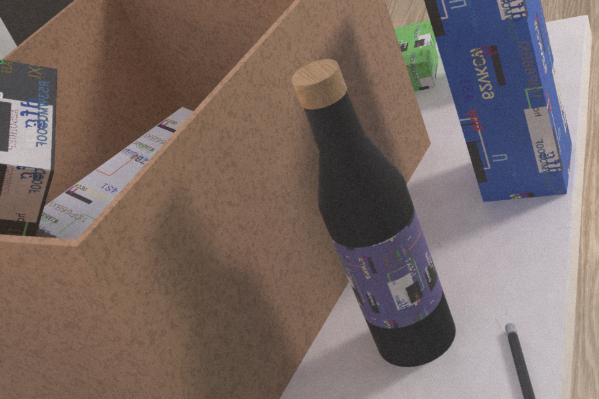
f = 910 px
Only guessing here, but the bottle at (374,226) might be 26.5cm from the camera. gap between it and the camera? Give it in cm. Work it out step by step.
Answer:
Physical span ≈ 5.8 cm
Endpoints: (327, 230), (410, 196)
Apparent span = √((410 - 327)² + (230 - 196)²) = 90 px
Depth = focal length × physical span / apparent span = 910 × 5.8 / 90 = 58.6 cm
